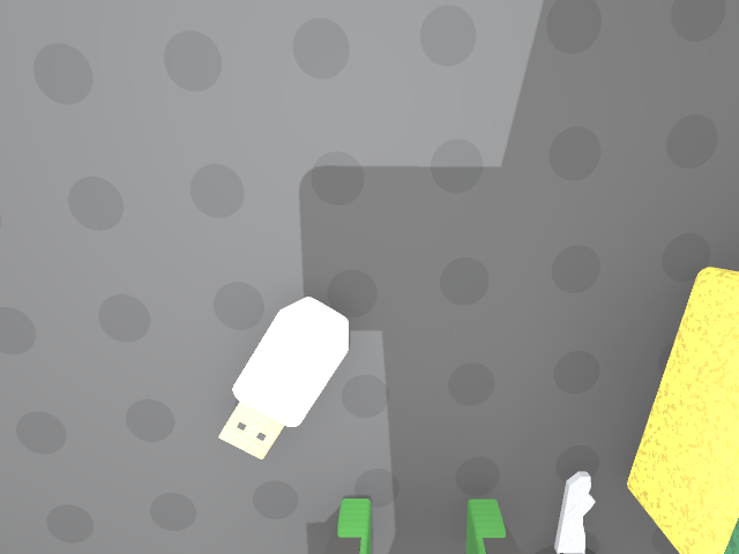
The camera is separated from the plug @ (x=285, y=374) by 108 millimeters.
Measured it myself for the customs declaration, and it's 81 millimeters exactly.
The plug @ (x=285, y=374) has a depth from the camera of 81 millimeters.
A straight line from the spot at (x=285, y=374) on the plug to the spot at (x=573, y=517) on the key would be 65 millimeters long.
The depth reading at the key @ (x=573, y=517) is 92 millimeters.
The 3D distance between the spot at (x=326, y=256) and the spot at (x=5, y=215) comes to 53 millimeters.
